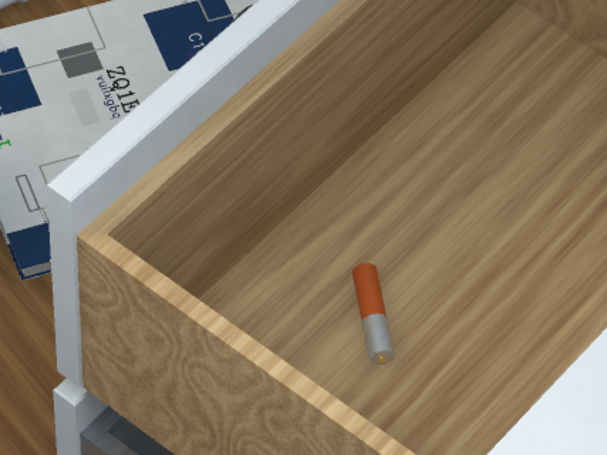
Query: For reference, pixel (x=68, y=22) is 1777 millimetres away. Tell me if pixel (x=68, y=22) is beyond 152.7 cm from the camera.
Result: Yes.
